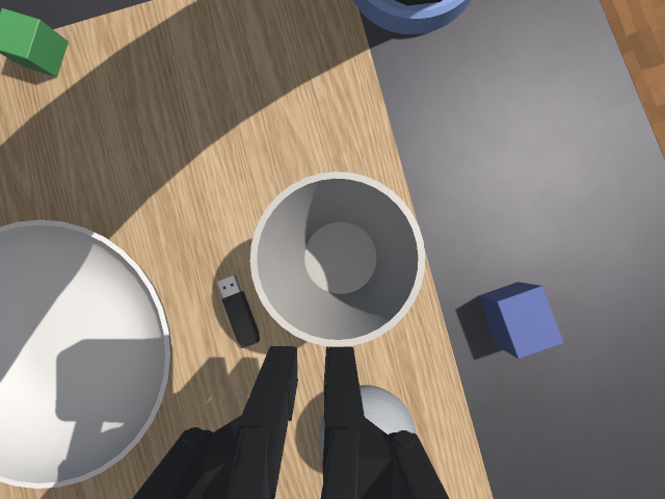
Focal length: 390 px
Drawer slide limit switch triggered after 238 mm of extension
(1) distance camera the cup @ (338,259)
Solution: 255 mm
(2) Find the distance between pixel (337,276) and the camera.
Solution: 255 mm
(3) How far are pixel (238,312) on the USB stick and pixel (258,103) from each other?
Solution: 140 mm
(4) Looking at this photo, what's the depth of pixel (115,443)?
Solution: 237 mm
